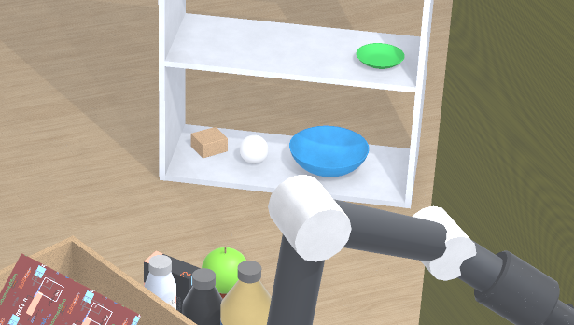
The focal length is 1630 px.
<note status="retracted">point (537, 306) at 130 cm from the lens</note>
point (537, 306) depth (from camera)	180 cm
